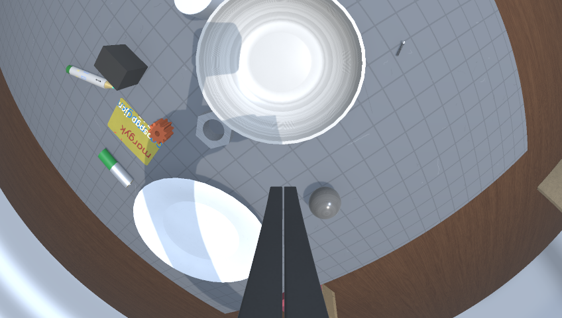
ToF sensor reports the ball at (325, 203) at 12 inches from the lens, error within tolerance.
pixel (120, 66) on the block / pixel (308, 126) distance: 10 inches
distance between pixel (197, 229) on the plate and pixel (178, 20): 13.8 inches
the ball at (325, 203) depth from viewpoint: 12 inches
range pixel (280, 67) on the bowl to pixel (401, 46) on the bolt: 6.4 inches
